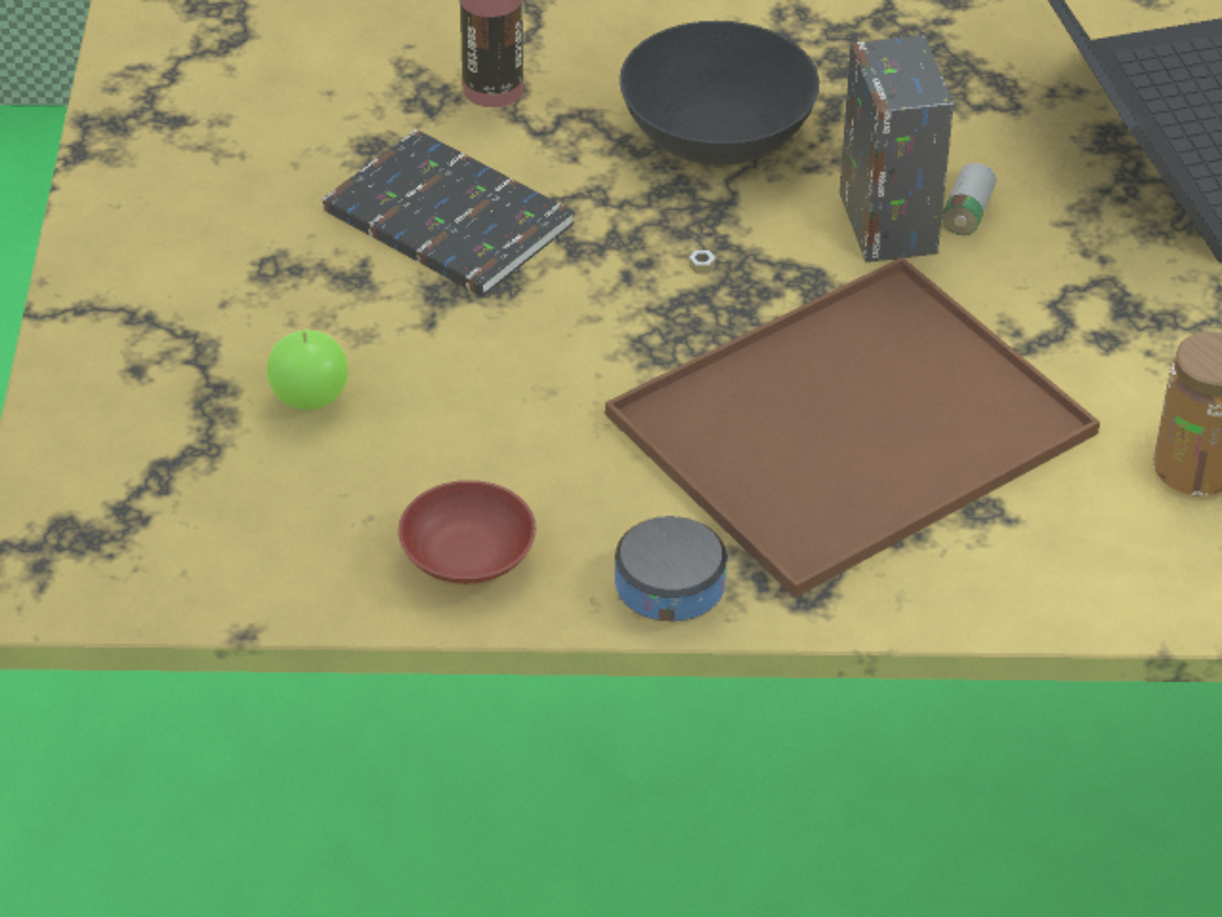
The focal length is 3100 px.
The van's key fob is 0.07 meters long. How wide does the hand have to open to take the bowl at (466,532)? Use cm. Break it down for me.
Depth ≈ 238.1 cm
Endpoints: (400, 532), (535, 532)
Span in pixels = 535 − 400 = 135 px
Real span = depth × span in pixels ÷ focal length = 238.1 × 135 ÷ 3100 = 10.4 cm
